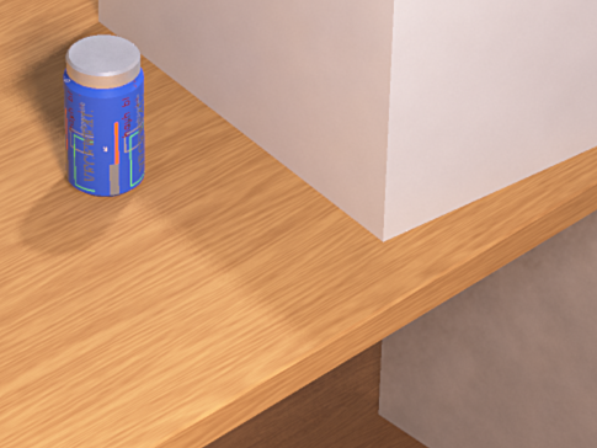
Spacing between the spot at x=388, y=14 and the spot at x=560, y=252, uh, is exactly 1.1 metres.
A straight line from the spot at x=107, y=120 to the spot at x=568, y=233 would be 1.03 metres long.
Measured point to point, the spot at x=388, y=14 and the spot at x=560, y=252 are 1.1 metres apart.
